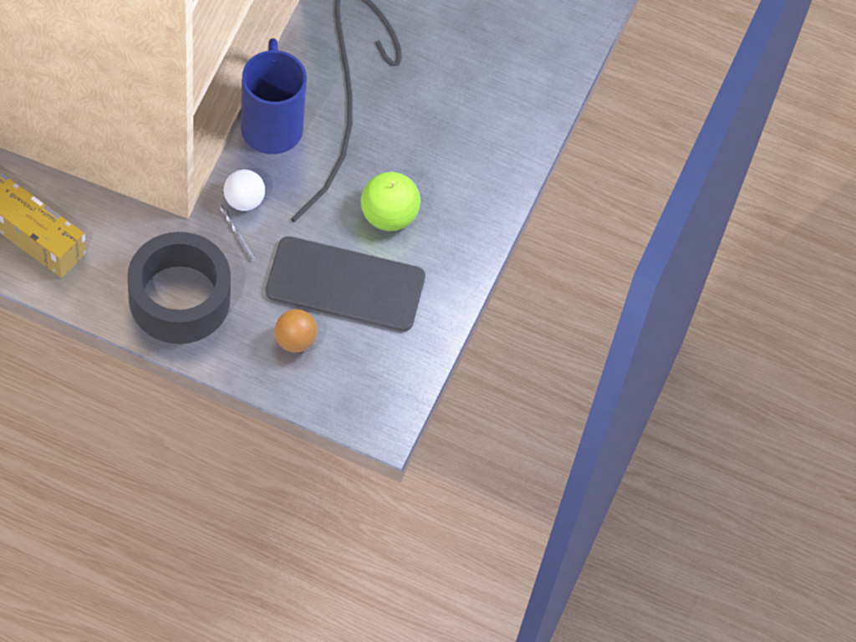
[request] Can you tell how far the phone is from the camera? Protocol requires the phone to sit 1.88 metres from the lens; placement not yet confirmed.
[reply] About 2.54 metres.
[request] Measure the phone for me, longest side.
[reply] About 0.16 metres.
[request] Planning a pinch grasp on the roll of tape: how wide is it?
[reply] About 0.1 metres.
